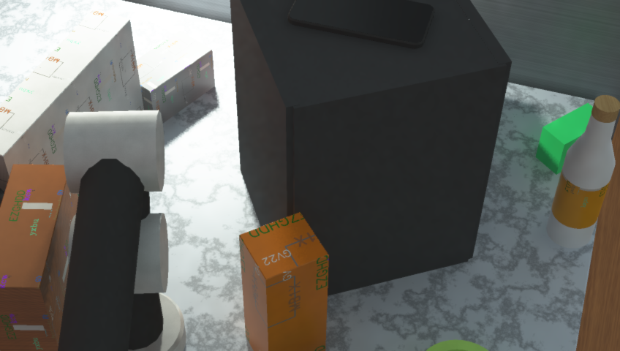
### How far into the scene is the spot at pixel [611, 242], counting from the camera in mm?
2434

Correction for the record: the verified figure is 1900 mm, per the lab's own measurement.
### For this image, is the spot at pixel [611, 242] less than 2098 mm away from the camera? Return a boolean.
True

